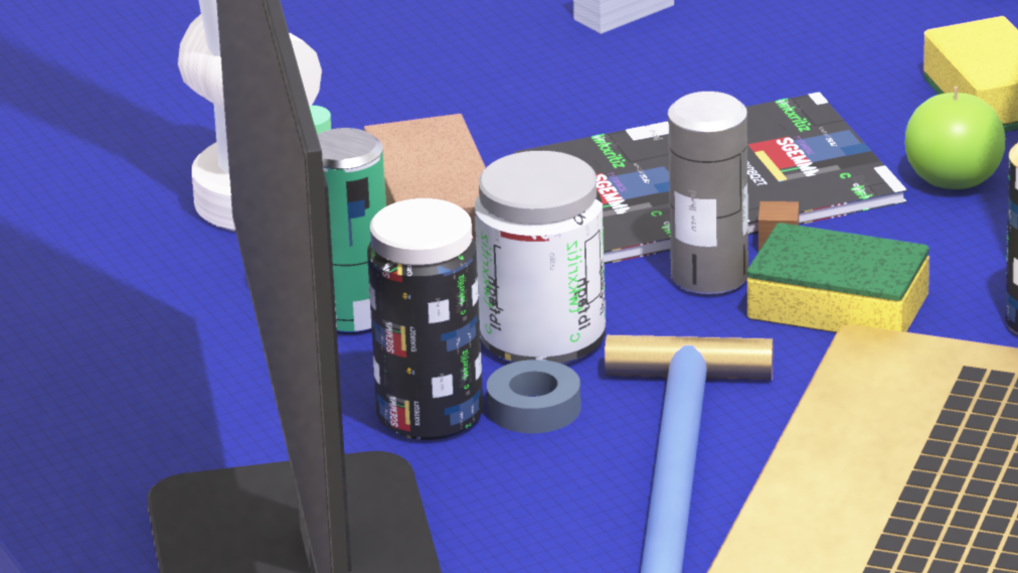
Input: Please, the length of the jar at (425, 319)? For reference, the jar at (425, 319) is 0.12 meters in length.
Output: 0.12 meters end to end.
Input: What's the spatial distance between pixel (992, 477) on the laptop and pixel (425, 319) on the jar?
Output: It comes to 0.29 meters.
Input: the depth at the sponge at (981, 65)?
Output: The camera is 2.49 meters from the sponge at (981, 65).
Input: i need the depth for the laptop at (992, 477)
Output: That's 2.15 meters.
